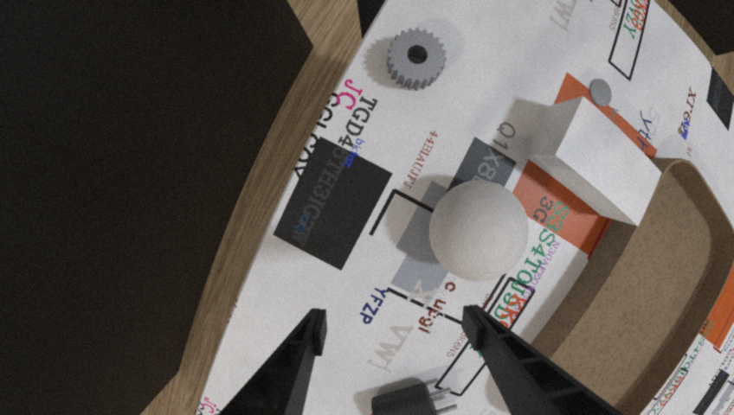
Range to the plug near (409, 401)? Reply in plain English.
It's 20.5 cm away.
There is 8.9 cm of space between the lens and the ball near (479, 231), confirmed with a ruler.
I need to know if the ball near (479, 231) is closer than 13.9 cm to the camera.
yep
